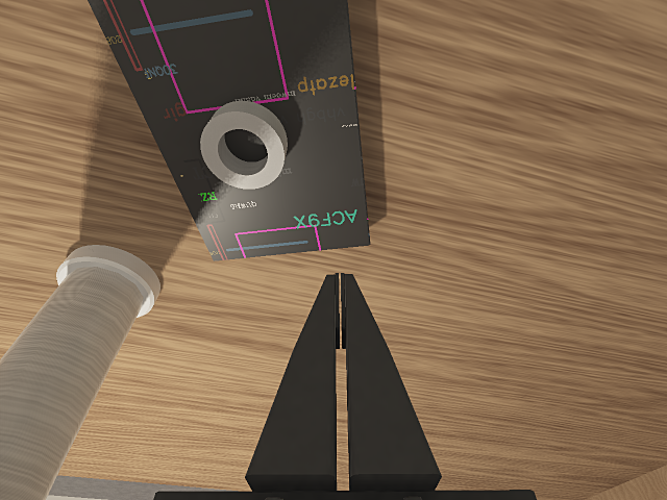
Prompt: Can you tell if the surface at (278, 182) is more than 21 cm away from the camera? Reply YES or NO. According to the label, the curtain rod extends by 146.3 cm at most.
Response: YES

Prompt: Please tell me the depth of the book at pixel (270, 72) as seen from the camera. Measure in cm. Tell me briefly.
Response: Approximately 21.8 cm.

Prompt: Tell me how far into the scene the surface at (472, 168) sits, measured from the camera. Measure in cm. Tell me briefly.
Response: Depth: 28.6 cm.

